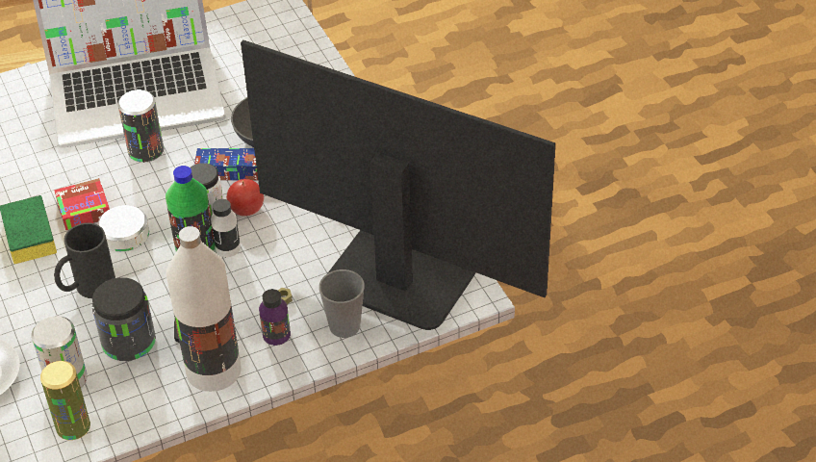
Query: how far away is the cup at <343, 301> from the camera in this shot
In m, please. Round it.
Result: 2.5 metres
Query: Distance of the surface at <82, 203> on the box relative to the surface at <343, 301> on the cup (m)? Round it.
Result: 0.6 metres
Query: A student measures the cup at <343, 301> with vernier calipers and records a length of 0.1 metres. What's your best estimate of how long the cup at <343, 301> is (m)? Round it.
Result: 0.1 metres
